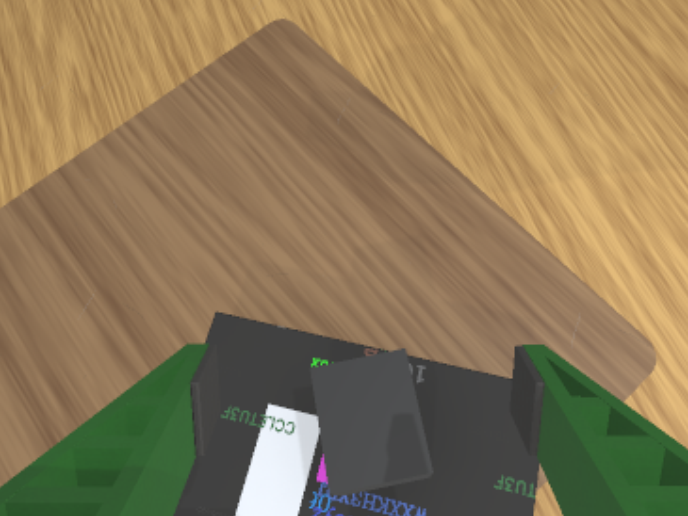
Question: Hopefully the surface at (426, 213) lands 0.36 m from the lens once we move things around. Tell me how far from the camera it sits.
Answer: Estimated at 0.379 m.

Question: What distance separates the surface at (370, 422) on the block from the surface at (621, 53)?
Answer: roughly 0.326 m

